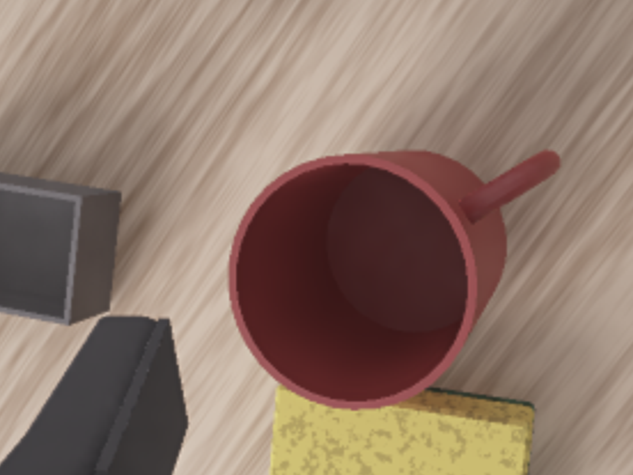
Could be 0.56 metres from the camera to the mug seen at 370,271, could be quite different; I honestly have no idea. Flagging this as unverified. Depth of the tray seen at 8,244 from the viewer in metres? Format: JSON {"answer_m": 0.461}
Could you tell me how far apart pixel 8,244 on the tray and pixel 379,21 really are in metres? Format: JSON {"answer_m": 0.222}
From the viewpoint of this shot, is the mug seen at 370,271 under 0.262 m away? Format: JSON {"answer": false}
